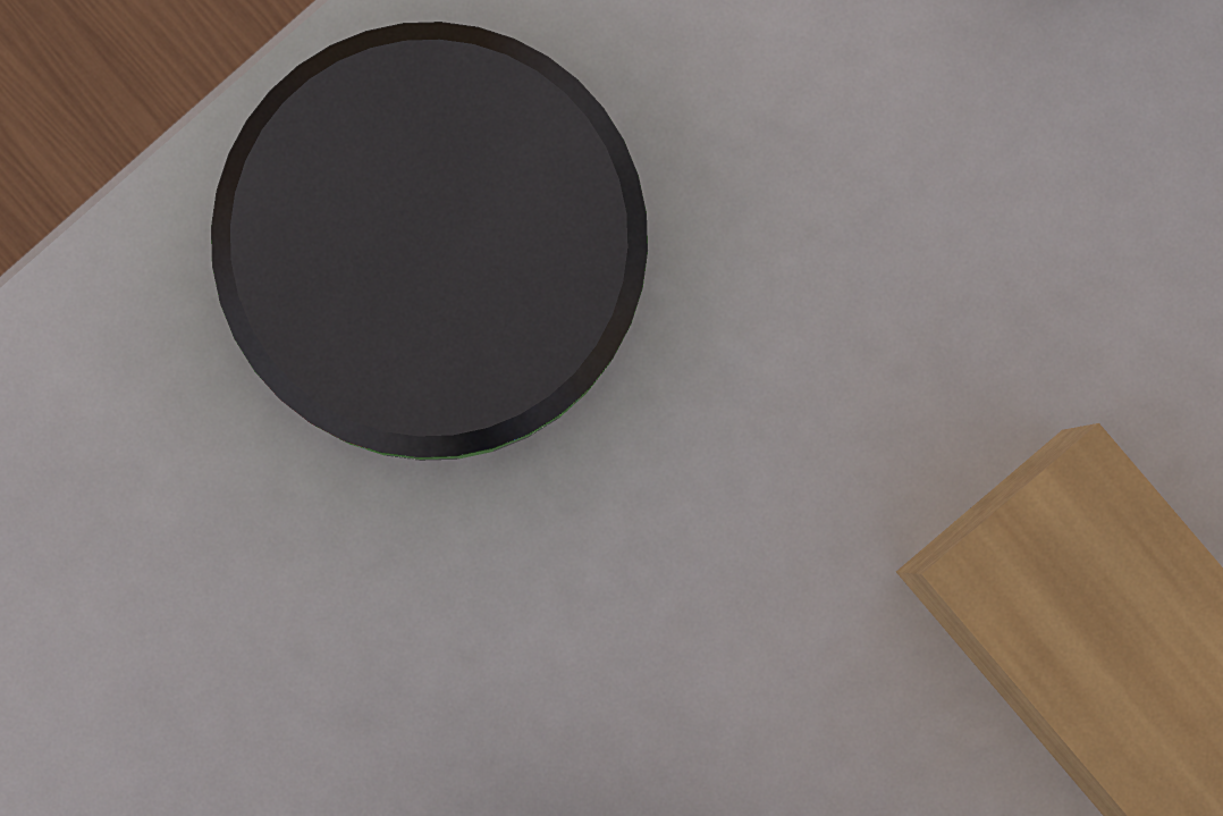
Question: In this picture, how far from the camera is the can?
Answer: 73.1 centimetres

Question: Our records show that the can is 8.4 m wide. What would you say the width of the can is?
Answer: That 8.4 m doesn't fit this picture. I'd estimate 8.4 centimetres.

